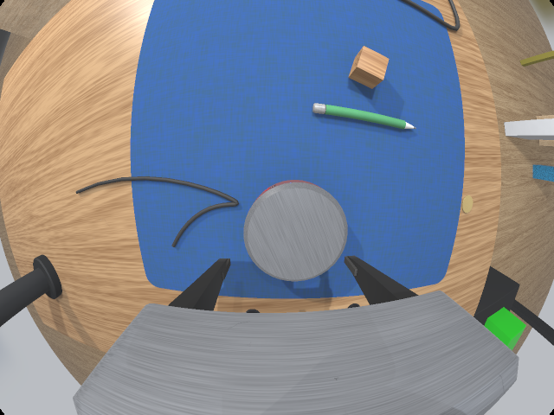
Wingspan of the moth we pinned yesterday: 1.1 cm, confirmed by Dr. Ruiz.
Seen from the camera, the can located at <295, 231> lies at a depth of 16.3 cm.
